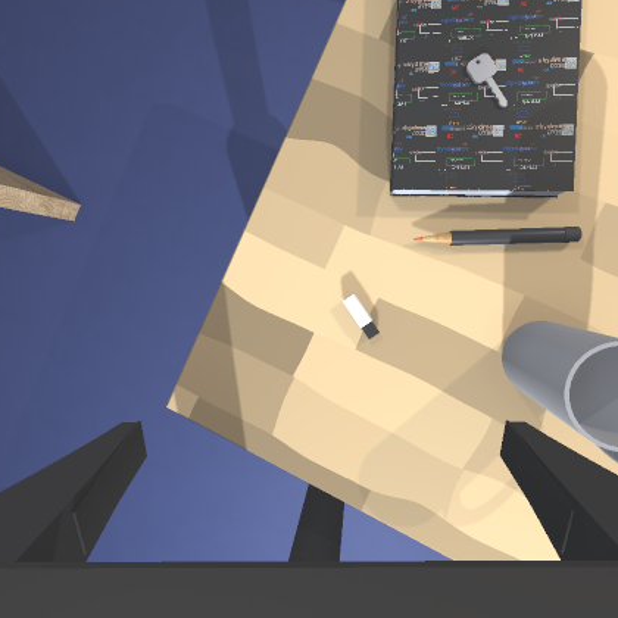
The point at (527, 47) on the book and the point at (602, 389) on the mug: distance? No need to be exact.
about 30 cm
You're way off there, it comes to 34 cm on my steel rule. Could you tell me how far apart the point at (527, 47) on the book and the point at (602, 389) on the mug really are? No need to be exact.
34 cm
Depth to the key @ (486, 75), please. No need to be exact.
about 32 cm
